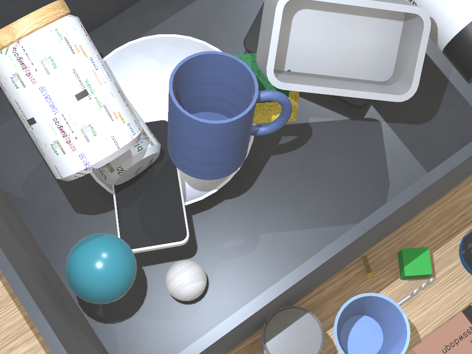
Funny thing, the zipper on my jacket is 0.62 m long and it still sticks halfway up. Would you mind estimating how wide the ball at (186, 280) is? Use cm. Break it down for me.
Distance ~ 85.1 cm
Edge pixels: (165, 280), (206, 280)
Size in pixels = 206 - 165 = 41 px
Focal length ~ 830 px
Physical size = distance * size in pixels / focal length = 85.1 * 41 / 830 = 4.2 cm
